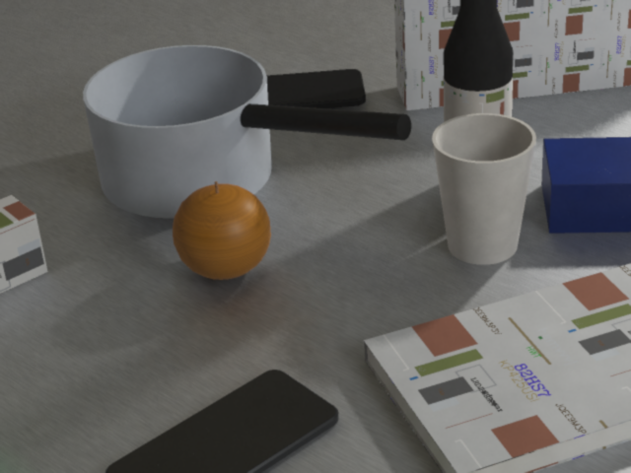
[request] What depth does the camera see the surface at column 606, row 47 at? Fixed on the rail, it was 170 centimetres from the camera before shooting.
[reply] 170 centimetres
